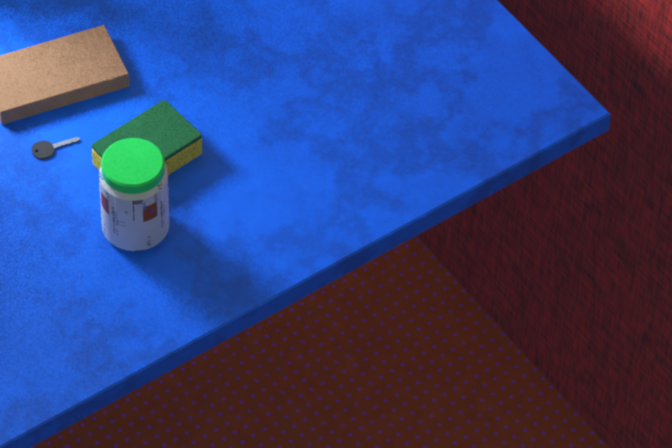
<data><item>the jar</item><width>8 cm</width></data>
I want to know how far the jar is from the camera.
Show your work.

Real size ≈ 8.0 cm (given)
Edges: (100, 195), (167, 193)
Size in the image = √((167 - 100)² + (195 - 193)²) = 67 px
Focal length ≈ 3190 px
Depth = focal length · real size / size in the image = 3190 · 8.0 / 67 = 380.9 cm
